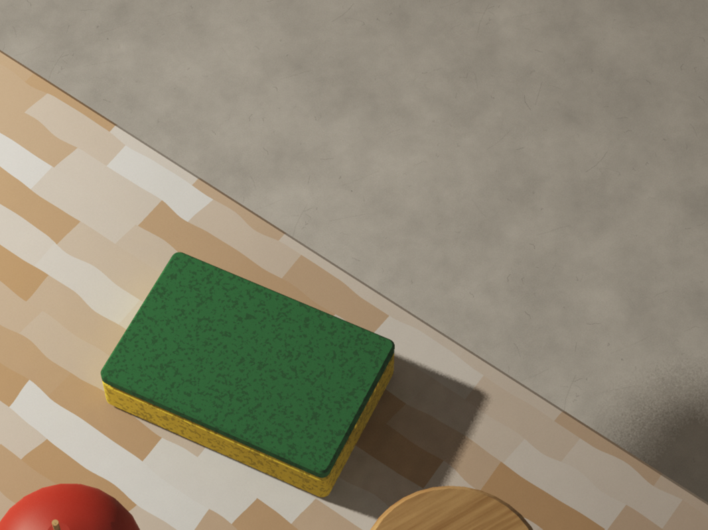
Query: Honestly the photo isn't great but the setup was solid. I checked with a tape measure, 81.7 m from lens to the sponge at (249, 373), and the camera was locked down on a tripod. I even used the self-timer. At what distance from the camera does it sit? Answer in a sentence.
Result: 81.7 m can't be right. It looks like about 81.7 centimetres.
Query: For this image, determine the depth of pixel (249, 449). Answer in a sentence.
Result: It's about 80.7 centimetres away.
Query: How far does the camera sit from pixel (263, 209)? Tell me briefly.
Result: Depth: 175.3 centimetres.
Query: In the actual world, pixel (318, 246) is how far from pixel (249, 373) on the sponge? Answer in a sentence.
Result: The distance is about 91.8 centimetres.
